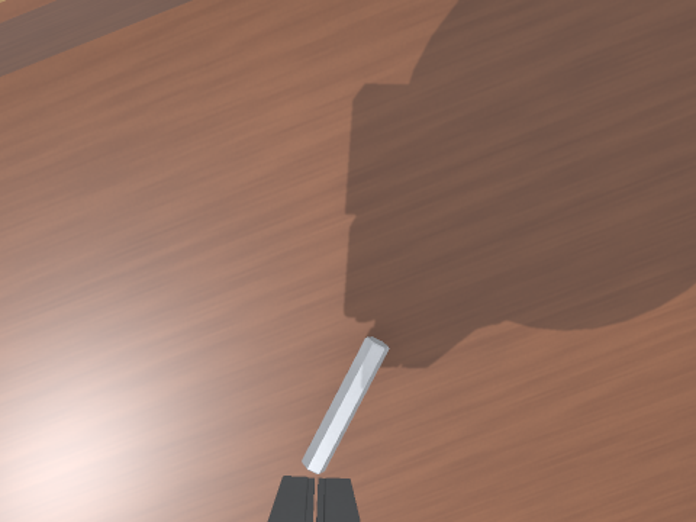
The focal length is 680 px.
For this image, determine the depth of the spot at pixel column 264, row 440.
About 179 mm.

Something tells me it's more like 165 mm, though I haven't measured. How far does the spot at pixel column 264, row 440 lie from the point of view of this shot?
About 179 mm.

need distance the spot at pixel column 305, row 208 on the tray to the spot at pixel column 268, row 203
About 9 mm.

